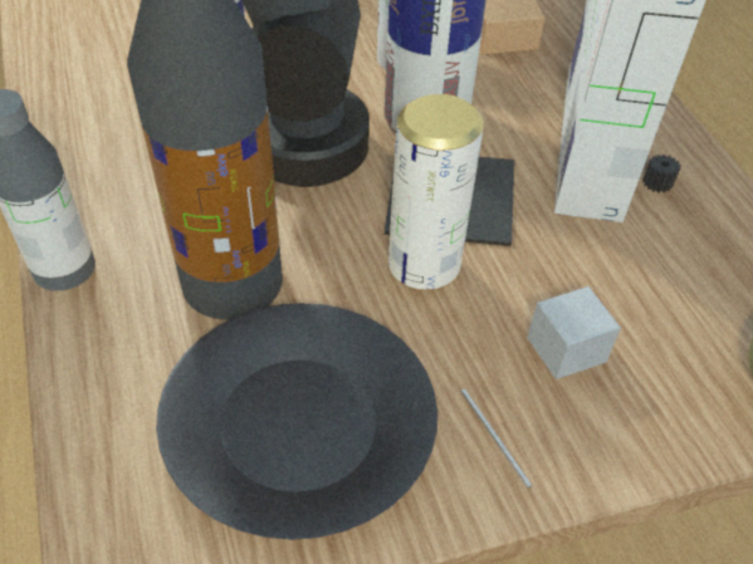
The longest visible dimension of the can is 13.6 centimeters.
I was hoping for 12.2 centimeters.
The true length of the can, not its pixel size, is 13.6 centimeters.
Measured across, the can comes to 5 centimeters.
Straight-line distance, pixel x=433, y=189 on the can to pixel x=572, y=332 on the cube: 12.7 centimeters.
